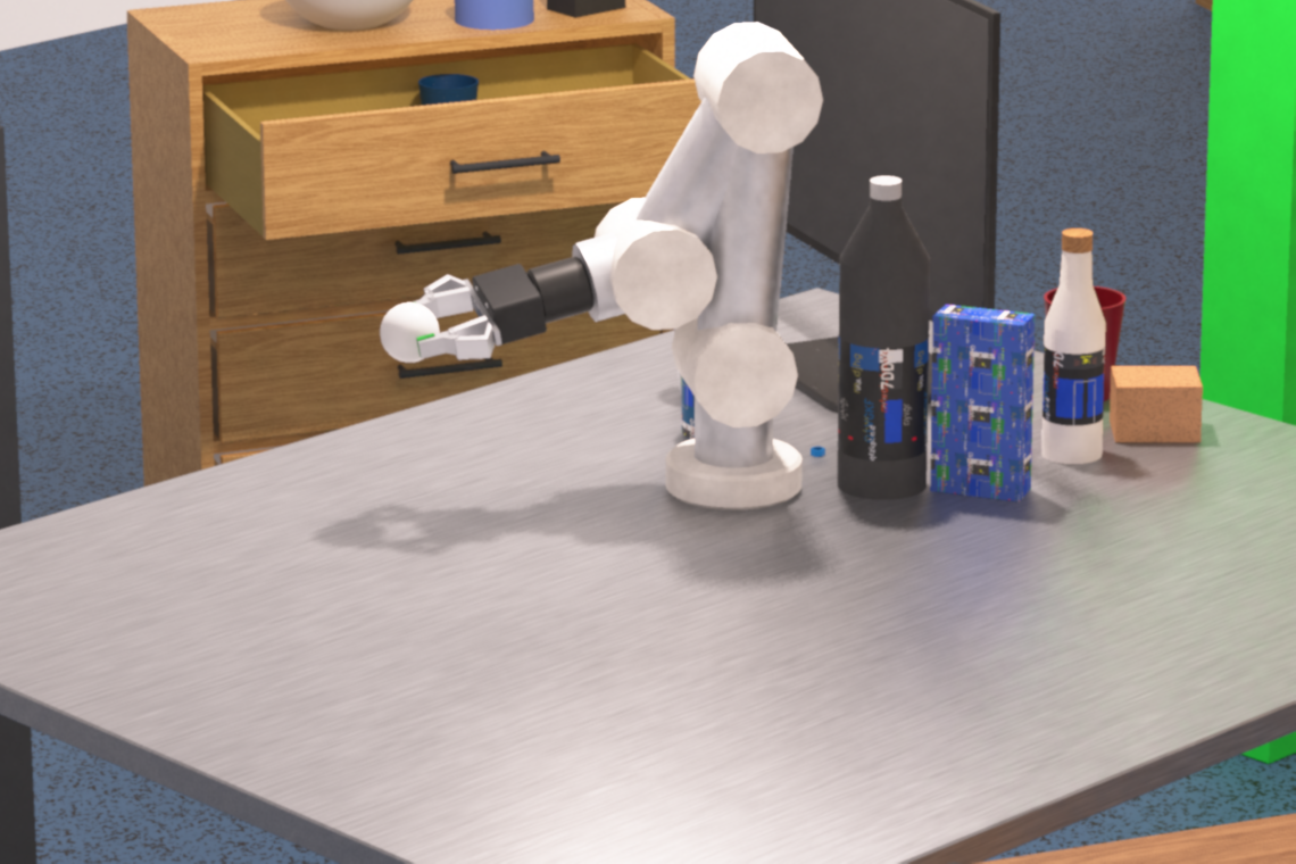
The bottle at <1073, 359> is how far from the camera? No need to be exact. about 4.9 metres
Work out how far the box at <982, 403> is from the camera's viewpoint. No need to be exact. about 4.8 metres
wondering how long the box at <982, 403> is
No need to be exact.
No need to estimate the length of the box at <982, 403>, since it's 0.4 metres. 0.4 metres
